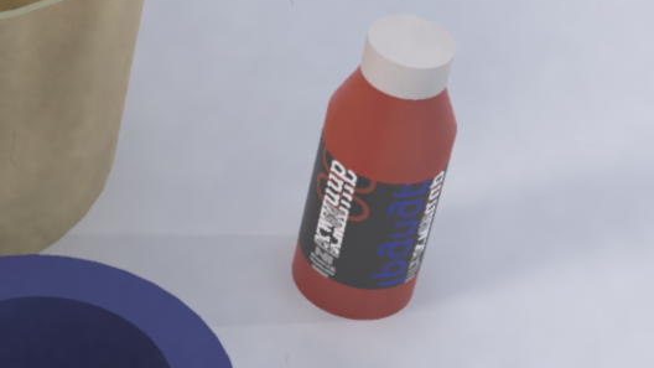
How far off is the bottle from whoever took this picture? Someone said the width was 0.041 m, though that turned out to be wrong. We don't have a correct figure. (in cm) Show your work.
Real size ≈ 4.5 cm
Edge pixels: (317, 150), (443, 183)
Size in the image = √((443 − 317)² + (183 − 150)²) = 130 px
Focal length ≈ 2130 px
Distance from the camera = focal length × real size ÷ size in the image = 2130 × 4.5 ÷ 130 = 73.7 cm
